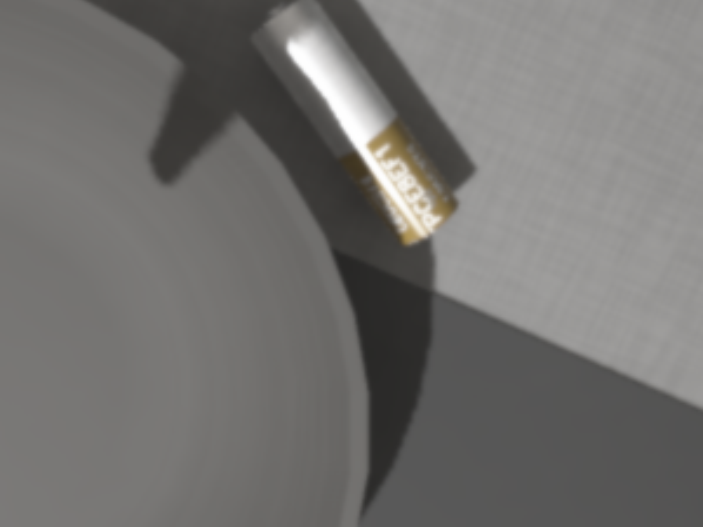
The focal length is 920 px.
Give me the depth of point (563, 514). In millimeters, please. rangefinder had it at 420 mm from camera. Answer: 420 mm
